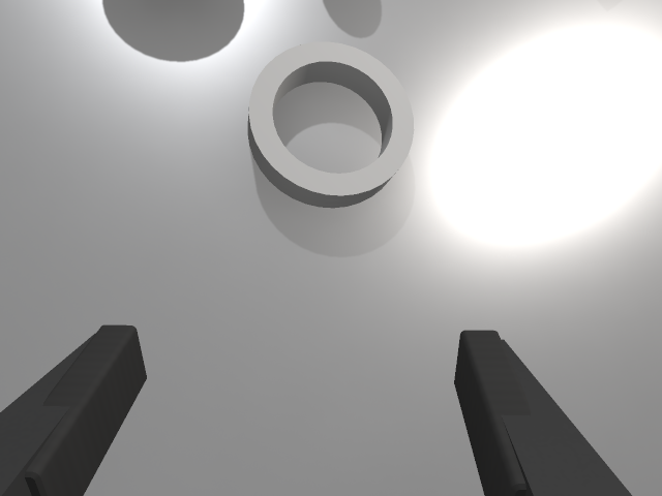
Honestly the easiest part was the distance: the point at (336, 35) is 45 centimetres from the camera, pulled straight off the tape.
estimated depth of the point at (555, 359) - 42 centimetres.
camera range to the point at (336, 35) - 45 centimetres.
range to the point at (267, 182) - 41 centimetres.
